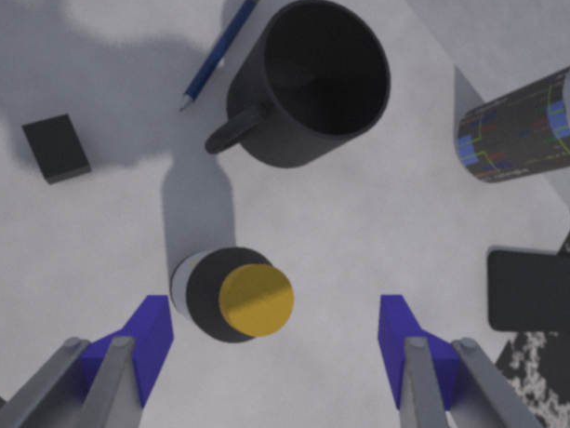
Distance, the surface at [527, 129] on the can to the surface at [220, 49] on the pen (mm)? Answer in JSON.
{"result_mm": 238}
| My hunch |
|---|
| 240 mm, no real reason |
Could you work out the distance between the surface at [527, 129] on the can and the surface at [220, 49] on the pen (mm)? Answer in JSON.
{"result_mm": 238}
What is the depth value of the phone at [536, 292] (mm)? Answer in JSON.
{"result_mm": 396}
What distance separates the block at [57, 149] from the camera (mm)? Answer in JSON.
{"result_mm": 251}
